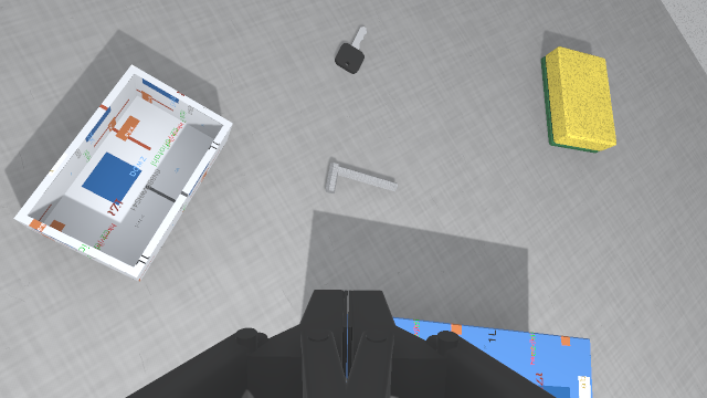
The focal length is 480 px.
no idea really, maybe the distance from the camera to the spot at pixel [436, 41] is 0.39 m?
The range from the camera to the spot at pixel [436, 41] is 0.459 m.
